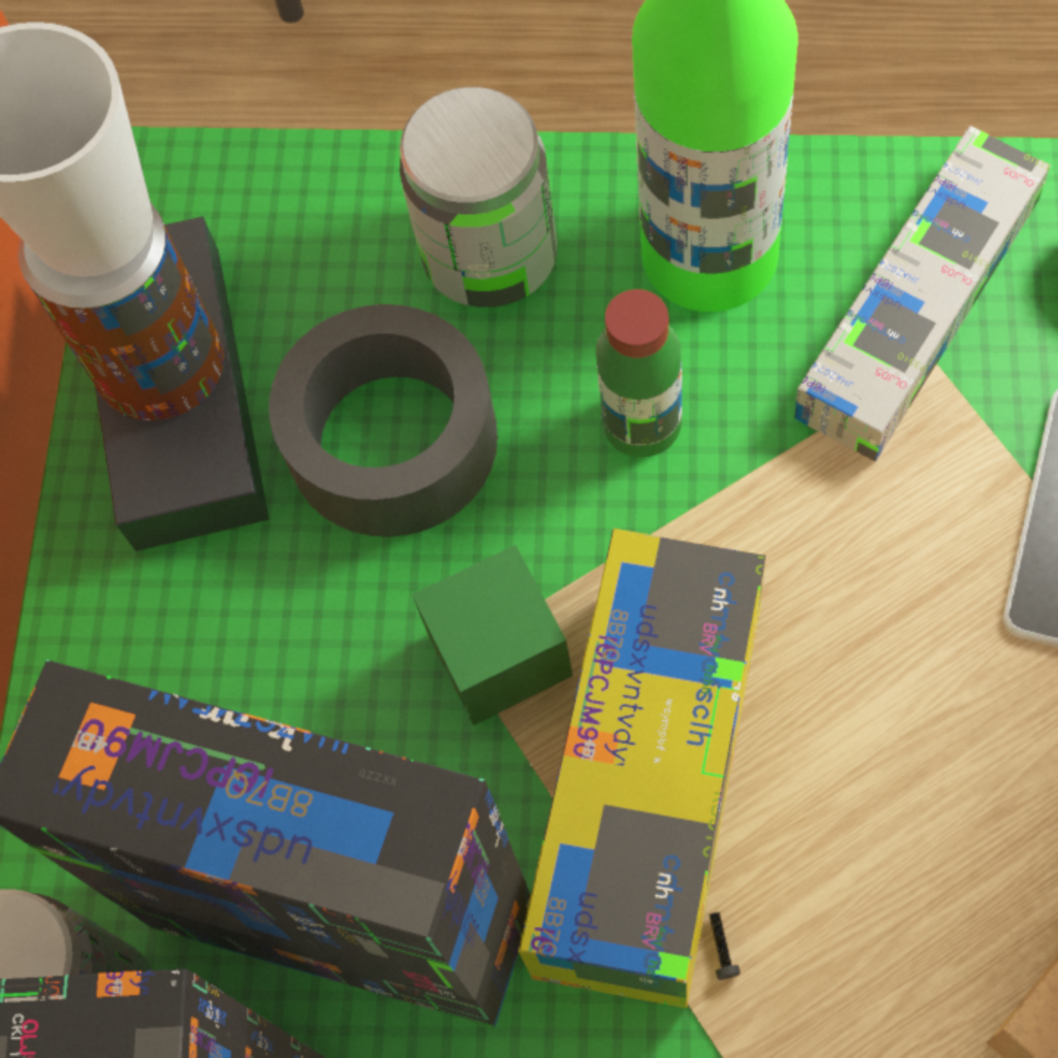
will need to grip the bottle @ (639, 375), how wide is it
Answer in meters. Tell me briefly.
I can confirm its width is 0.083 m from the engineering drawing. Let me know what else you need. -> 0.083 m wide.
